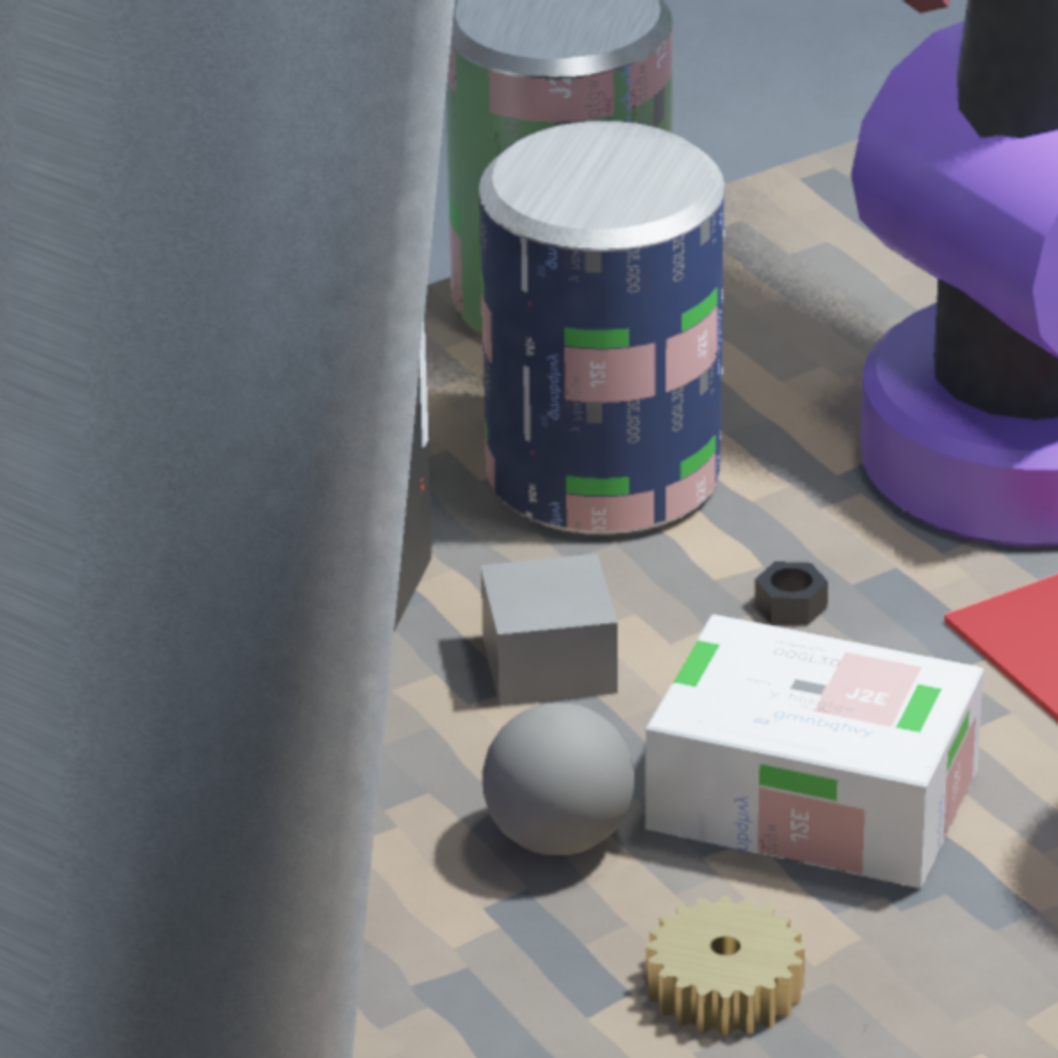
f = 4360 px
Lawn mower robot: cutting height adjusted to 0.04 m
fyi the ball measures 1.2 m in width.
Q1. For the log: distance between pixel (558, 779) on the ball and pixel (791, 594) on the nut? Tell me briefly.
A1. Around 0.14 m.

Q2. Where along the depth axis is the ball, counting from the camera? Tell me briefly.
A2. 1.2 m from the camera.

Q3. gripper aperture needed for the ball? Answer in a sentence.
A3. I think there's been a mix-up: it looks like 0.04 m, not 1.2 m.

